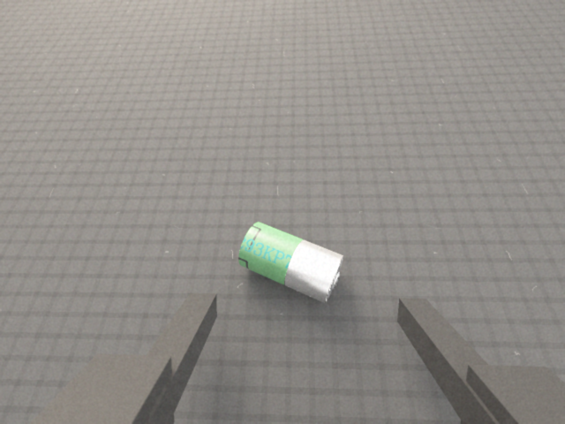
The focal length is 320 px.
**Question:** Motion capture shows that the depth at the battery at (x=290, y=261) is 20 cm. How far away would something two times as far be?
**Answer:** 40 cm

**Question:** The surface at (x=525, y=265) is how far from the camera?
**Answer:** 22.3 cm

